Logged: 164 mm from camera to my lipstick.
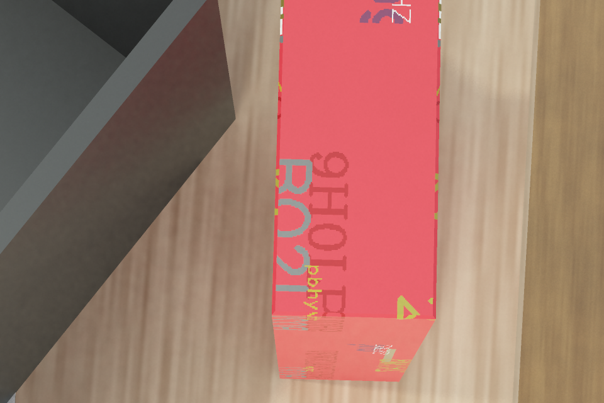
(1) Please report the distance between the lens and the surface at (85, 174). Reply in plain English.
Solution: The distance between the lens and the surface at (85, 174) is 569 mm.
